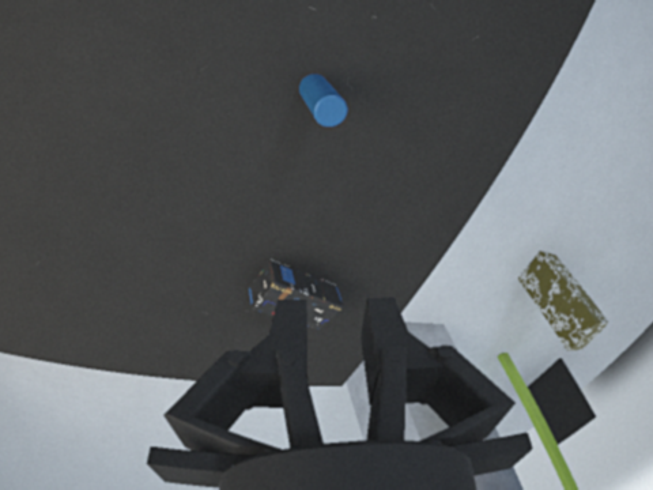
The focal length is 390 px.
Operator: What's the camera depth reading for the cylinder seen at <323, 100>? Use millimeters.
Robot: 226
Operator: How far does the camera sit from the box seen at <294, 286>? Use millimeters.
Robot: 360
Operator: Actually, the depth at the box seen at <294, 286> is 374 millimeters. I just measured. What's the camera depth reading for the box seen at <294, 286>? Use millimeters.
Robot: 374
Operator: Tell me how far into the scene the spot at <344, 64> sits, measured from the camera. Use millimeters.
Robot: 273
